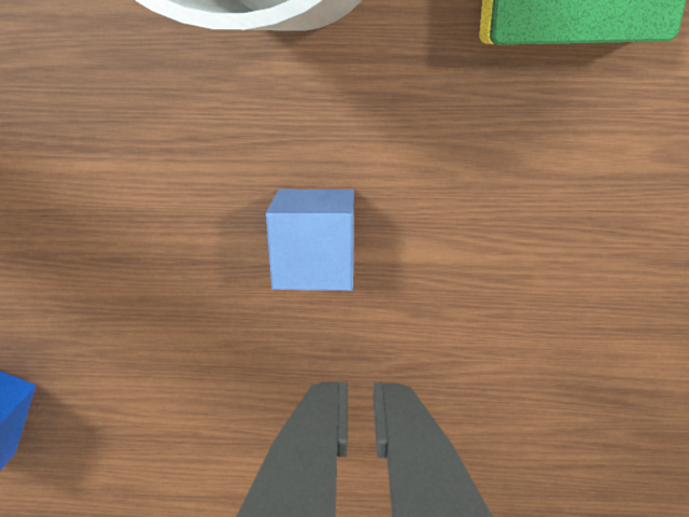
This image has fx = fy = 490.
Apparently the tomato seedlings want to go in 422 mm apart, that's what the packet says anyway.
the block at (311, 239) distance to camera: 208 mm.
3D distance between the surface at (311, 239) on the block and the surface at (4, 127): 156 mm.
